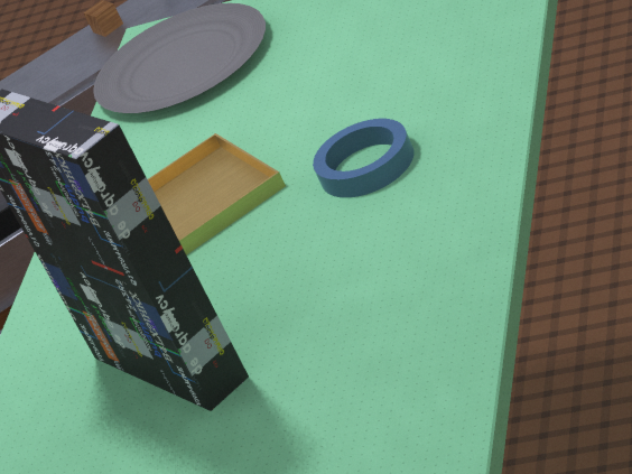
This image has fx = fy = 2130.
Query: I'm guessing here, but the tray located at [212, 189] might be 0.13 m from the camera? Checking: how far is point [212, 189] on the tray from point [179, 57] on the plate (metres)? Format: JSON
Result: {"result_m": 0.33}
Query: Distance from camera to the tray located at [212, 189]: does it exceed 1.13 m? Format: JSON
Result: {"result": true}
